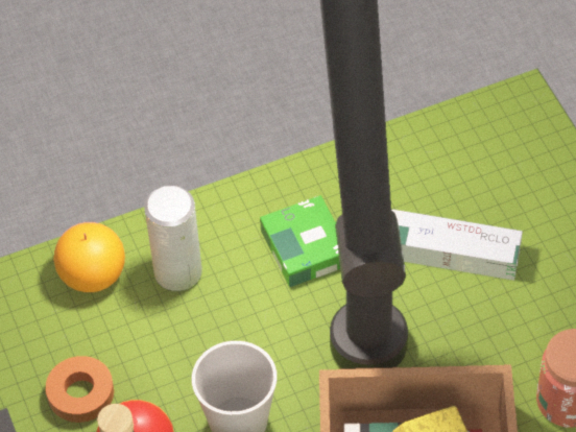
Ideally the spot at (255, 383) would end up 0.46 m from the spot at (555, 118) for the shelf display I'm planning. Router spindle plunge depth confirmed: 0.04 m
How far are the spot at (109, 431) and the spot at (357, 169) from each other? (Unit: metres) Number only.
0.33
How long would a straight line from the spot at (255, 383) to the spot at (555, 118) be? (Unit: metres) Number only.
0.52
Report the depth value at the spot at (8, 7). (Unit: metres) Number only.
3.28
